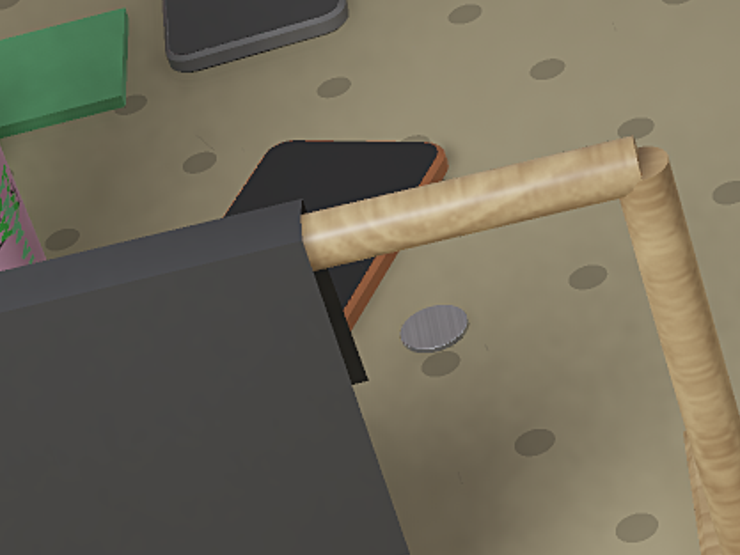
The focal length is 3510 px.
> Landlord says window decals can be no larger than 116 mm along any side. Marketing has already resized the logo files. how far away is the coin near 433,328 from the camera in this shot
Approximately 1127 mm.
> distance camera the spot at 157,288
Its depth is about 895 mm.
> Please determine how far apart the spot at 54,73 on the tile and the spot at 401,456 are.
Looks like 297 mm.
